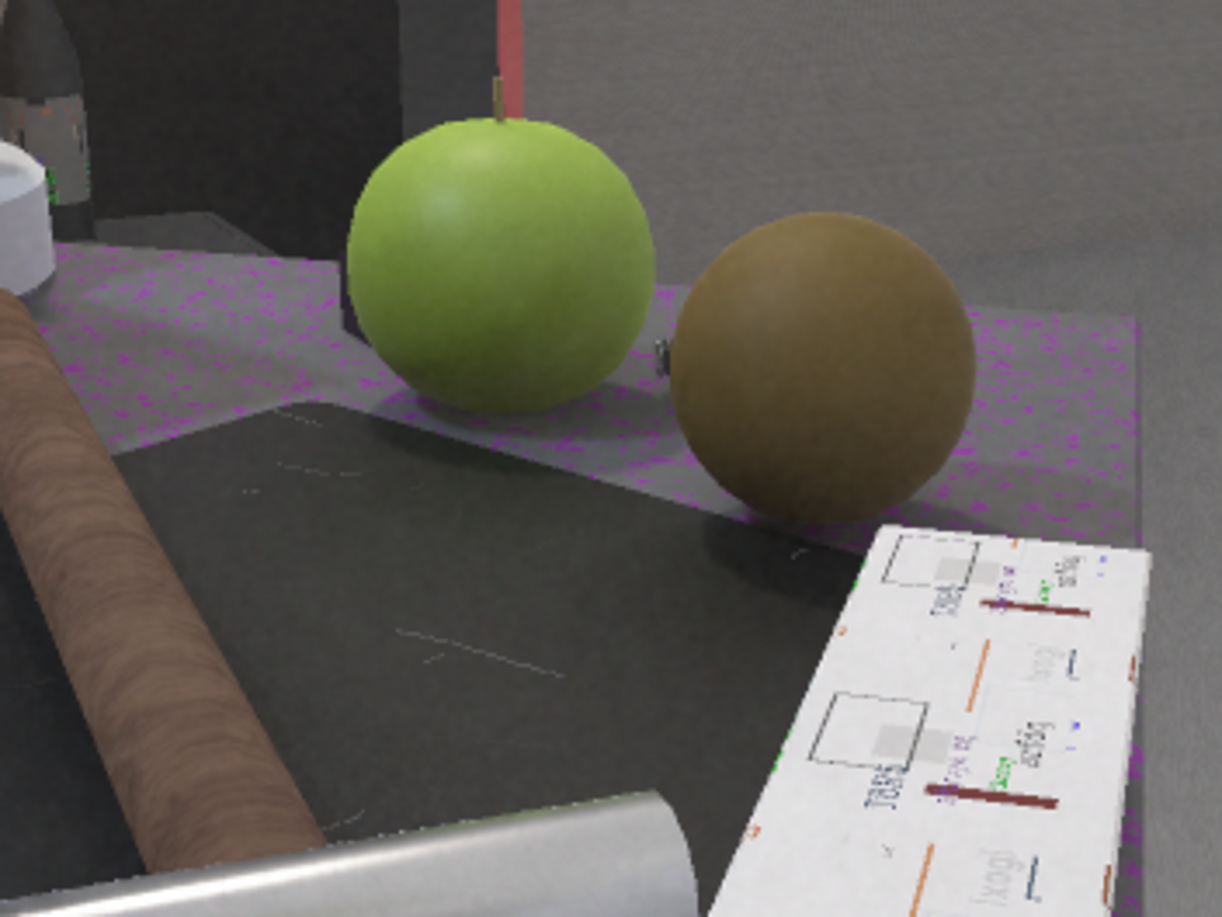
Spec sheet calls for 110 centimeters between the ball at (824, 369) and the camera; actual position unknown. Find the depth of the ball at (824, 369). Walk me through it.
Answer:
Real span: about 6.3 cm
Edges: (671, 368), (973, 368)
Apparent span = 973 - 671 = 302 px
Focal length: about 2190 px
Distance from the camera = focal length * real span / apparent span = 2190 * 6.3 / 302 = 45.7 cm
